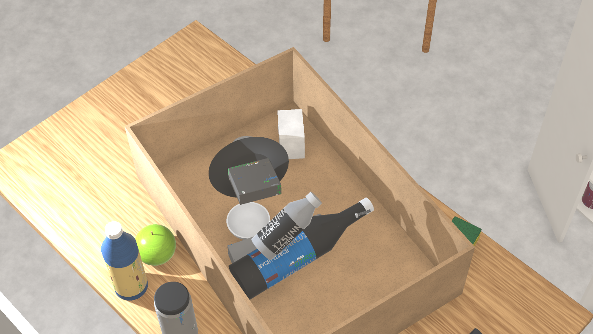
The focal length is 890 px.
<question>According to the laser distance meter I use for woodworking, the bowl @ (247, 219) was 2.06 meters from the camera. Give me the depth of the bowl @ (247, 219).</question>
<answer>2.06 meters.</answer>
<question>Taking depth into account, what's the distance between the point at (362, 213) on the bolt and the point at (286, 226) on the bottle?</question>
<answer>0.21 meters.</answer>
